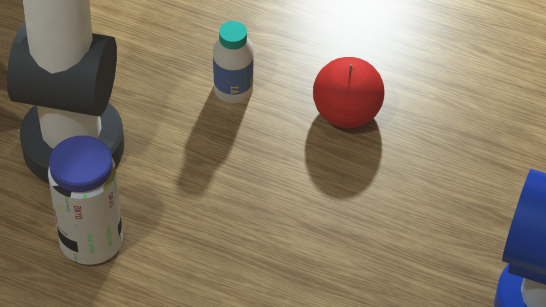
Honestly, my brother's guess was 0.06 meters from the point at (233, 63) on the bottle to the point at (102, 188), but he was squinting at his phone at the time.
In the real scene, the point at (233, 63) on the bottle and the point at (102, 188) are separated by 0.25 meters, point to point.
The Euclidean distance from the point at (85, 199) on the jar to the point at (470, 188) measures 0.43 meters.
